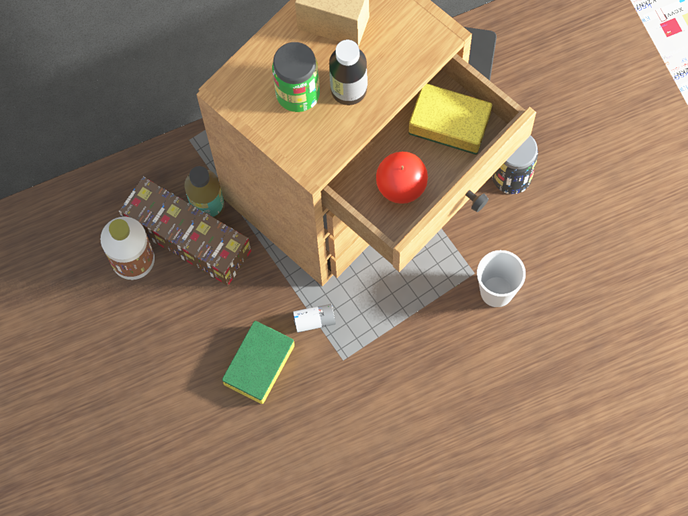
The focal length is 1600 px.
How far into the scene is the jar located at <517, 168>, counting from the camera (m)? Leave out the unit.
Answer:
2.46
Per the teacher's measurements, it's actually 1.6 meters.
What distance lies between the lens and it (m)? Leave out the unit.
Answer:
1.6
